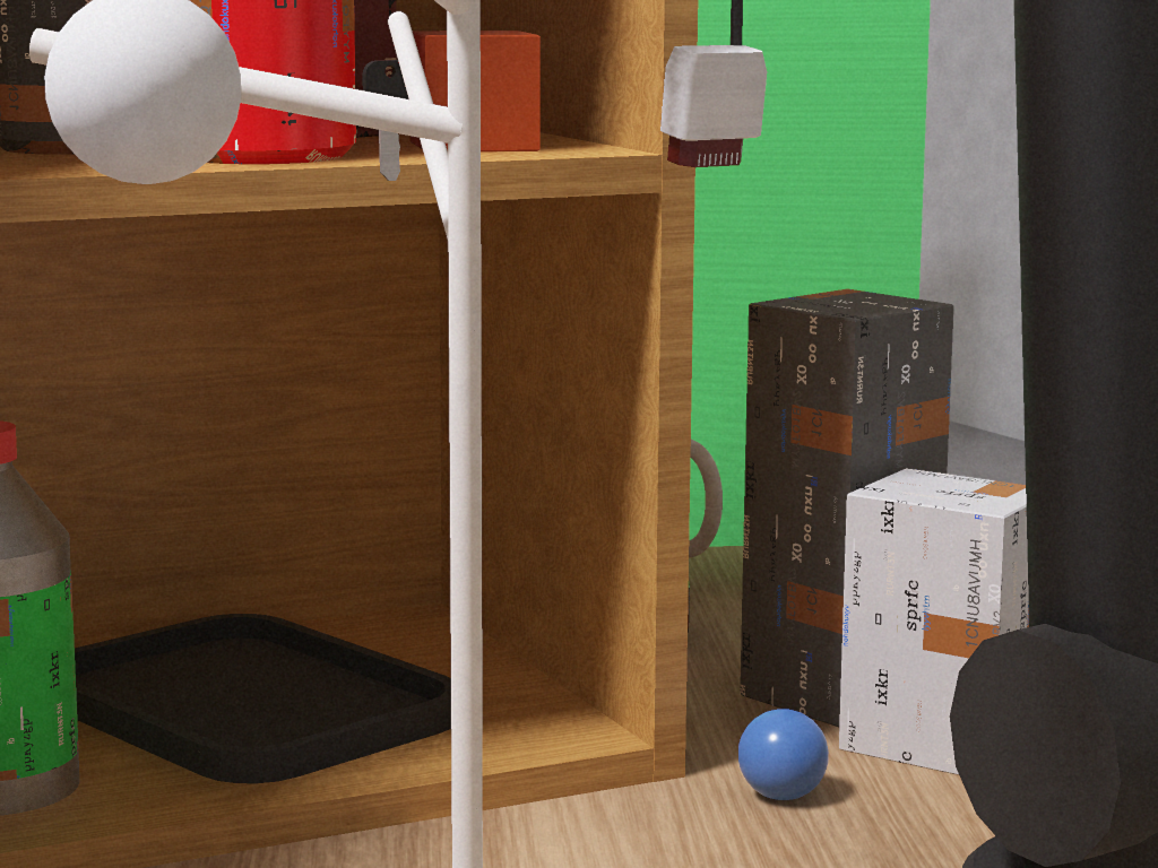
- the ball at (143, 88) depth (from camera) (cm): 48.7
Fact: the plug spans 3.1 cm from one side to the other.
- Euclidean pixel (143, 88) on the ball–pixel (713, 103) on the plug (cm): 23.2
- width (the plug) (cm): 3.1
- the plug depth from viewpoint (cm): 68.1
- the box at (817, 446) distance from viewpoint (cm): 110.1
